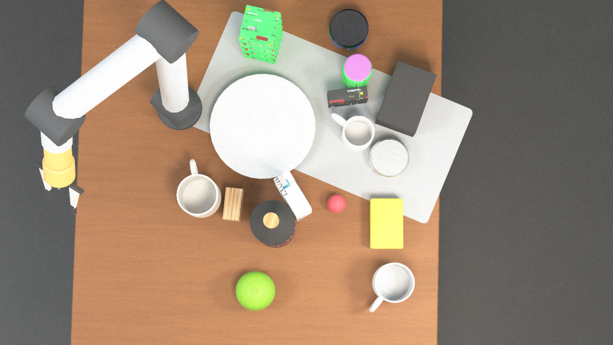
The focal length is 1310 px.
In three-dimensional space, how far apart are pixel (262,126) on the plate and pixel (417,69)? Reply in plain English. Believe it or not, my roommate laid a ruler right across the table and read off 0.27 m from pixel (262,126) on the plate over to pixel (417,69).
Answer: Straight line: 0.27 m.
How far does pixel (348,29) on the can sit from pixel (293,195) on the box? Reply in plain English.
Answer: 0.31 m
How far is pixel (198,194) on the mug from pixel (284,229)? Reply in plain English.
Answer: 0.25 m
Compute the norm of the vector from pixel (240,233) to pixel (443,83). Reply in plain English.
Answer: It comes to 0.86 m.
